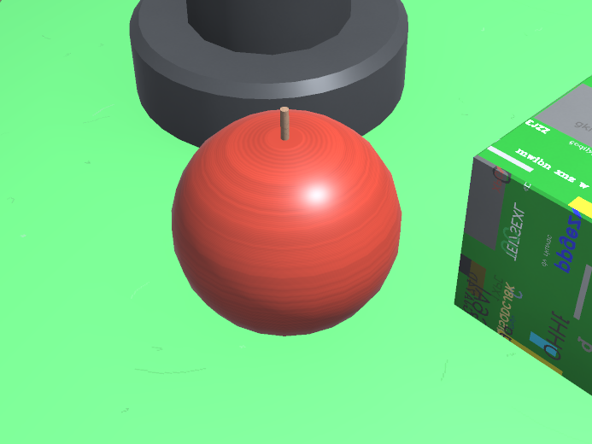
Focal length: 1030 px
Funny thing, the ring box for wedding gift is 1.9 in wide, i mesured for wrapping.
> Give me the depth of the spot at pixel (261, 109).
Roughly 14.8 in.
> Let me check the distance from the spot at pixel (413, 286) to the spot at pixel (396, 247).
Roughly 1.5 in.
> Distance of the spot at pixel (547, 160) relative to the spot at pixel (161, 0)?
Roughly 7.5 in.
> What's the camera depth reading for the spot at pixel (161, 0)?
Roughly 16.4 in.
